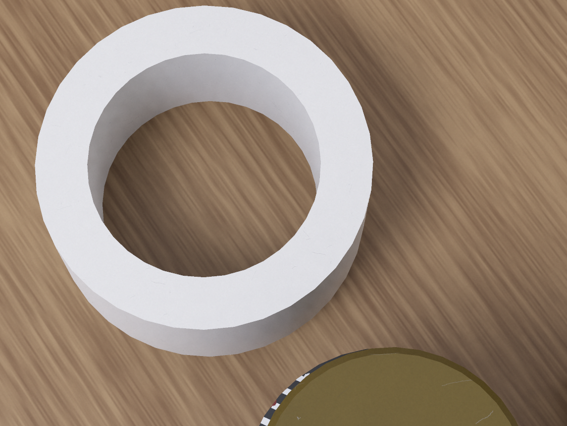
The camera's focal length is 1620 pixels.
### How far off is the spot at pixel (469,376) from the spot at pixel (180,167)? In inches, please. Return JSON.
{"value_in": 7.1}

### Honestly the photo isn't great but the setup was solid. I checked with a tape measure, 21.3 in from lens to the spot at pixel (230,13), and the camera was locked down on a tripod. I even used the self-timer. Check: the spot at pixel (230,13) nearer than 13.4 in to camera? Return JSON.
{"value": false}

